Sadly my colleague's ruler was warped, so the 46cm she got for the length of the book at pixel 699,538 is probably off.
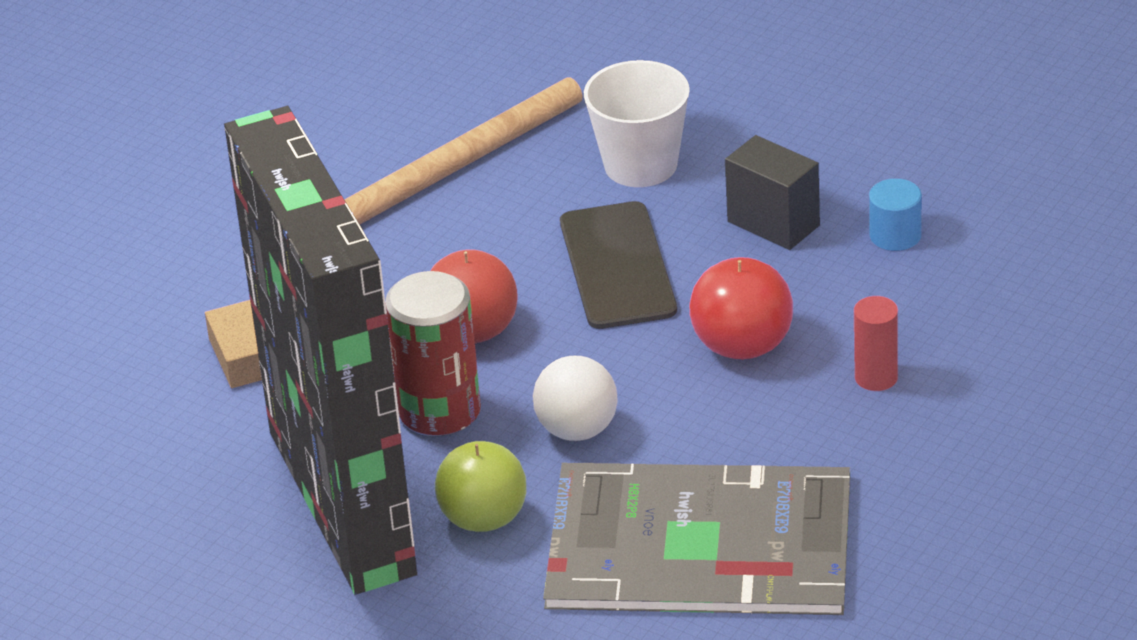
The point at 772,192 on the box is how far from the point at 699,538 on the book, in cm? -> 38cm
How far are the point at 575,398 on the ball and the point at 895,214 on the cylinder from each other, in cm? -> 35cm
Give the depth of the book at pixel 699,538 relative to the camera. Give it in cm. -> 278cm
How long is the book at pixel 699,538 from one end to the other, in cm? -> 22cm
